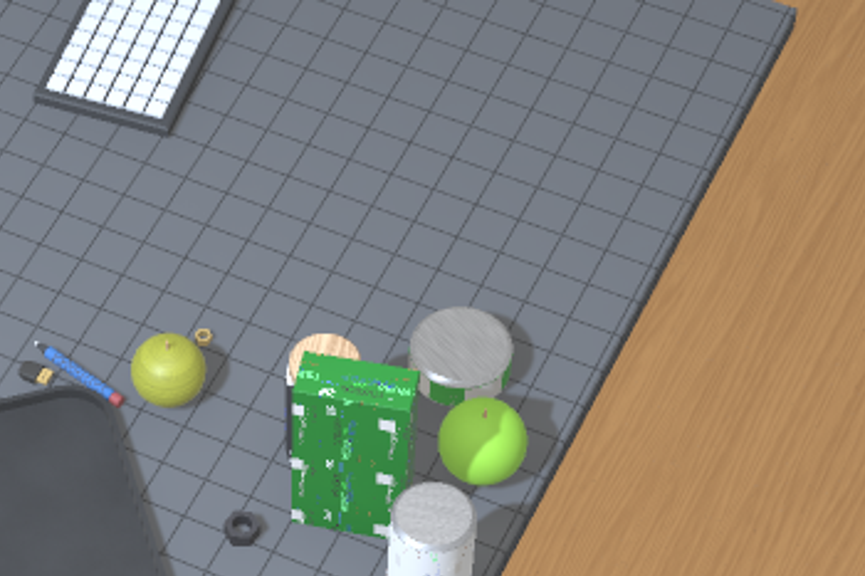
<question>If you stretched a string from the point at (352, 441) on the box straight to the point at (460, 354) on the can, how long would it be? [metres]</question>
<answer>0.2 m</answer>
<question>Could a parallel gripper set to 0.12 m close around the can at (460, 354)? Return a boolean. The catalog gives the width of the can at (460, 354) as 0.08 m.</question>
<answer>true</answer>
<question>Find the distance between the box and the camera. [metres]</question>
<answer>2.32 m</answer>
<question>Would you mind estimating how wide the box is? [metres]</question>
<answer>0.09 m</answer>
